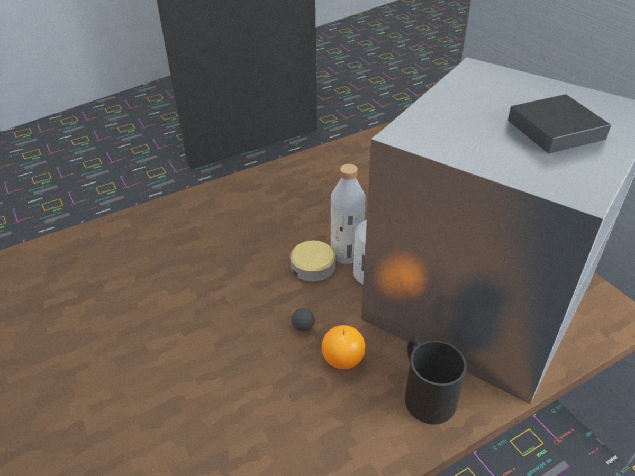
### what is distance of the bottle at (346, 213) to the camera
approx. 106.1 cm

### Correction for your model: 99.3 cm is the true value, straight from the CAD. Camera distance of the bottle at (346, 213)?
99.3 cm

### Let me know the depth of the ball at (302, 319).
approx. 92.8 cm

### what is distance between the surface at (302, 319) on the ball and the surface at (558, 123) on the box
approx. 46.2 cm

